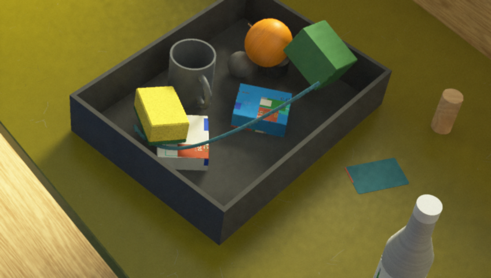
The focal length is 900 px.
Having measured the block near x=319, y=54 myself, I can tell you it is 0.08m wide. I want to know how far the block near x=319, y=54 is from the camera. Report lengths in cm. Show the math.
Real size ≈ 8.0 cm (from the question)
Opposite edges: (299, 71), (339, 38)
Size in pixels = √((339 - 299)² + (71 - 38)²) = 52 px
Depth = focal length × real size / size in pixels = 900 × 8.0 / 52 = 138.5 cm
